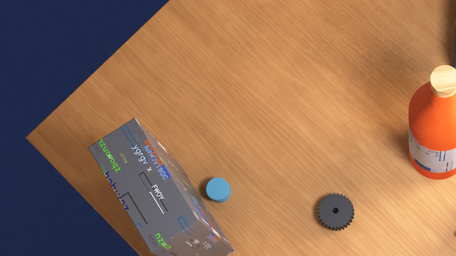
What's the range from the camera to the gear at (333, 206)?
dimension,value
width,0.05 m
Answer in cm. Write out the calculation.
True size = 5.0 cm (given)
Opposite edges: (318, 214), (353, 209)
Size in the image = √((353 - 318)² + (214 - 209)²) = 35 px
Focal length ≈ 980 px
Depth = focal length × true size / size in the image = 980 × 5.0 / 35 = 140.0 cm
